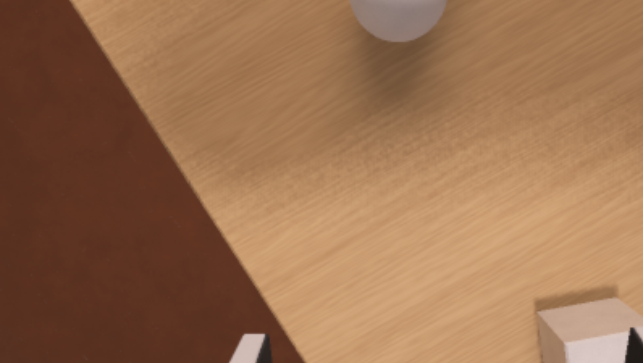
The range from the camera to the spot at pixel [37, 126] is 122.7 cm.
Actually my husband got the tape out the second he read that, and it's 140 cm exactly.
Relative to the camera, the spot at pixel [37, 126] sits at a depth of 140 cm.
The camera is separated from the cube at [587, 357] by 32.6 cm.
